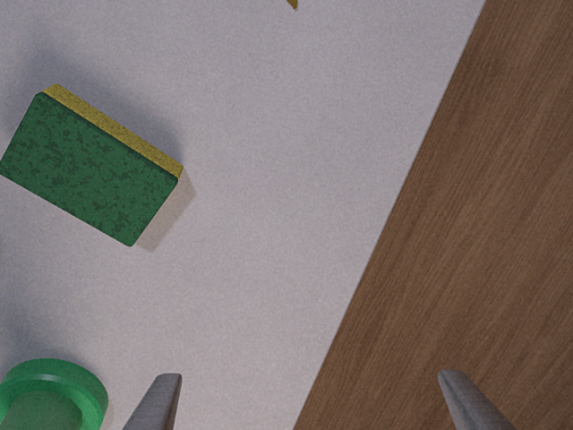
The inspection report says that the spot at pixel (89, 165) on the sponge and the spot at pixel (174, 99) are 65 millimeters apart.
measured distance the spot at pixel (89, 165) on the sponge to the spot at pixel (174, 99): 65 millimeters
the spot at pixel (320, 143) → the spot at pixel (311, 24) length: 74 millimeters
